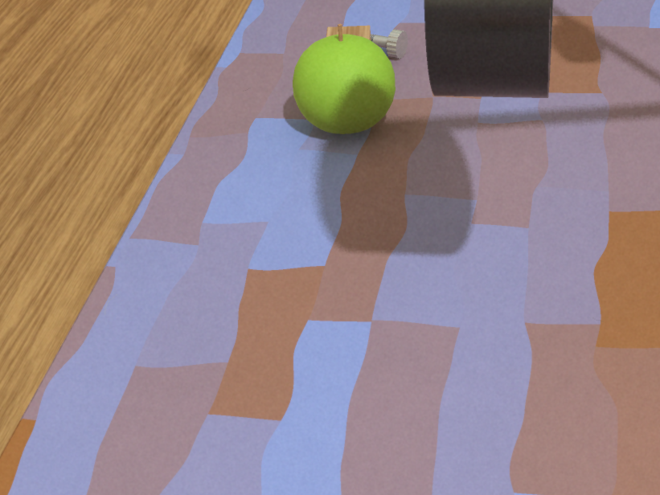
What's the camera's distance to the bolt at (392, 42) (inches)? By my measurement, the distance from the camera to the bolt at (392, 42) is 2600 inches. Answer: I think there's been a mix-up: it looks like 33.2 inches, not 2600 inches.
